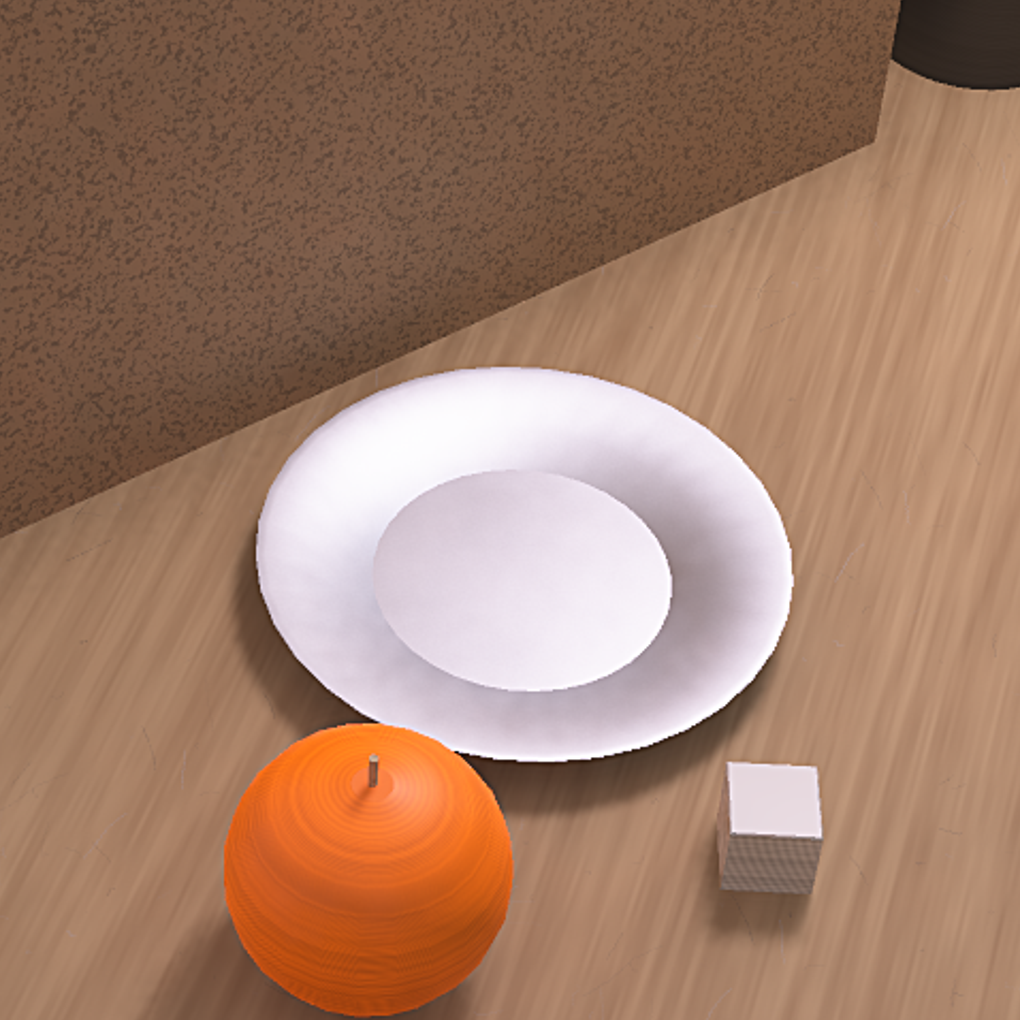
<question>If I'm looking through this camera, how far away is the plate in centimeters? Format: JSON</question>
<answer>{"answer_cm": 93.7}</answer>
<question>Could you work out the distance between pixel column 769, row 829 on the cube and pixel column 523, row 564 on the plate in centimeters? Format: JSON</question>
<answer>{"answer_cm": 13.2}</answer>
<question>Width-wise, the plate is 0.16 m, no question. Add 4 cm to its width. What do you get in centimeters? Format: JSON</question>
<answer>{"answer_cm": 20}</answer>
